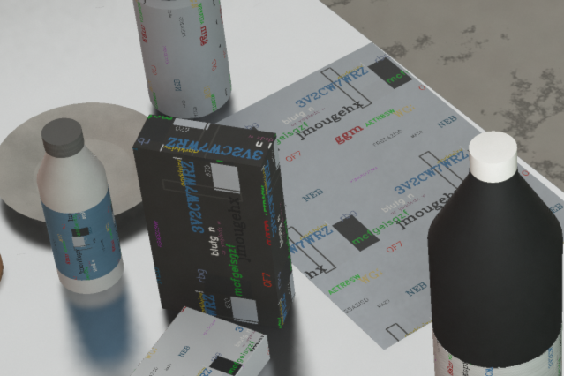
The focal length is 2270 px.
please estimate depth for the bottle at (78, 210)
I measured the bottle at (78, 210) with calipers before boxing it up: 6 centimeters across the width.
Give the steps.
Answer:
Actual size = 6.0 cm (as stated)
Edge pixels: (43, 212), (110, 198)
Apparent size = sqrt((110 - 43)^2 + (212 - 198)^2) = 68 px
Distance from the camera = focal length * actual size / apparent size = 2270 * 6.0 / 68 = 200.3 cm
